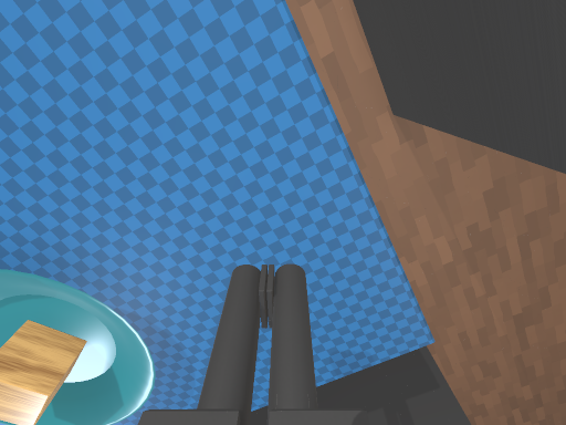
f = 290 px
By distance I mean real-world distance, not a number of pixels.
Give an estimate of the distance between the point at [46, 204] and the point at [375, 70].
My estimate is 82.1 cm.

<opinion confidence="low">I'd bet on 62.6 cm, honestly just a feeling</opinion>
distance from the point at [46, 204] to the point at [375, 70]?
It's about 82.1 cm.

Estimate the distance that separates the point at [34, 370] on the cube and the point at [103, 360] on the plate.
5.1 cm or so.

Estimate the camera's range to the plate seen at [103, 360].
24.2 cm from the camera.

